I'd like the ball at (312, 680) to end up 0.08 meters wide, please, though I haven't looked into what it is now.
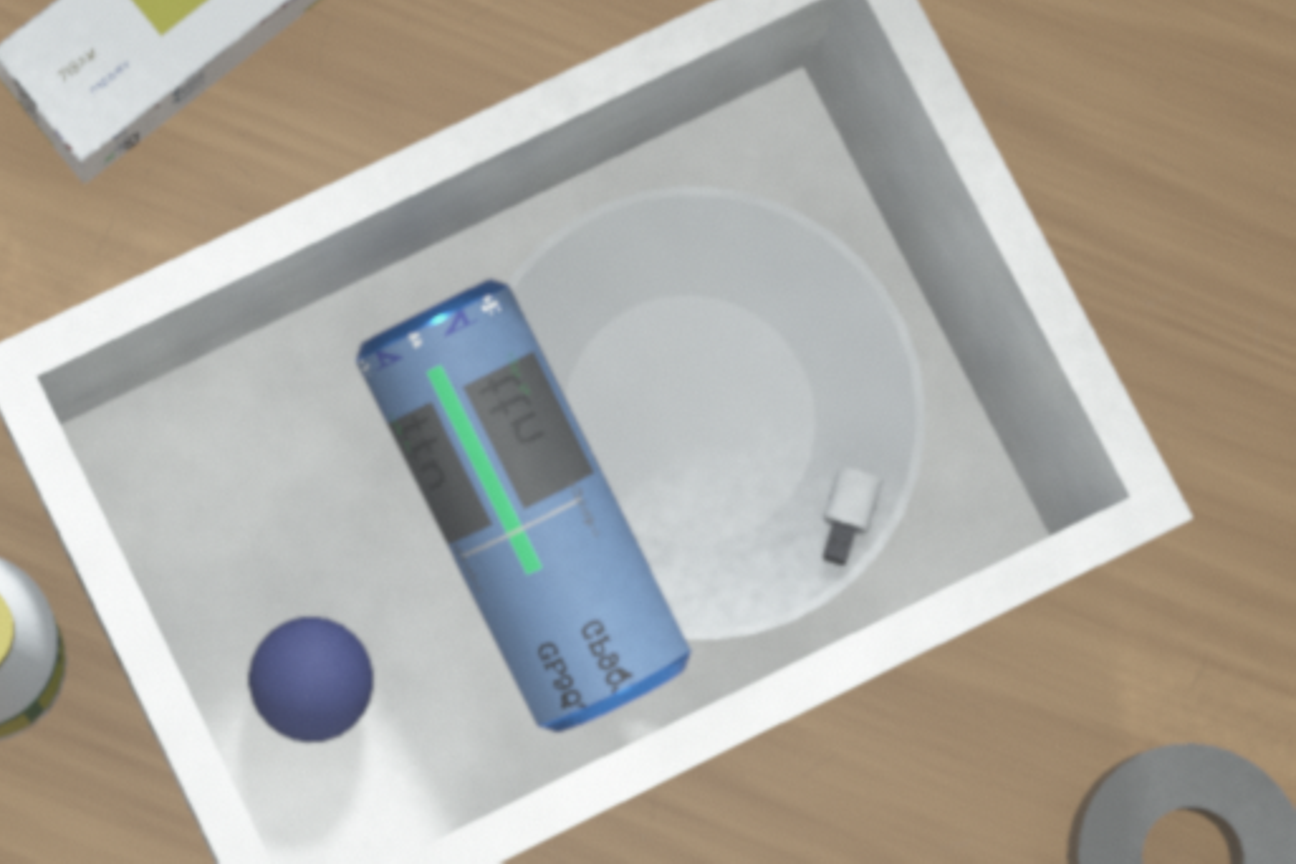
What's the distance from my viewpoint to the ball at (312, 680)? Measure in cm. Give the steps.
True span ≈ 3.9 cm
Endpoints: (248, 679), (372, 679)
Span in the image = 372 − 248 = 124 px
Focal length ≈ 4100 px
Distance = focal length × true span / span in the image = 4100 × 3.9 / 124 = 129.0 cm
